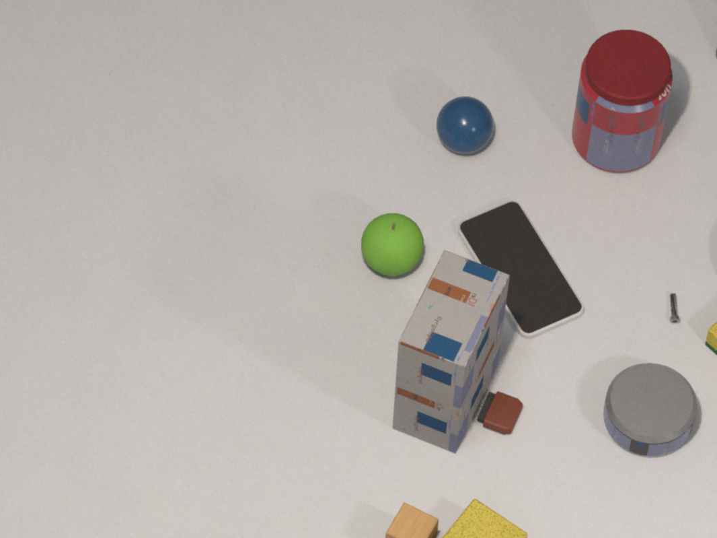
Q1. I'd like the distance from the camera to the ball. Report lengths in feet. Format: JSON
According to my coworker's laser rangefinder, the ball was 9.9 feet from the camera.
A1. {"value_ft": 9.9}

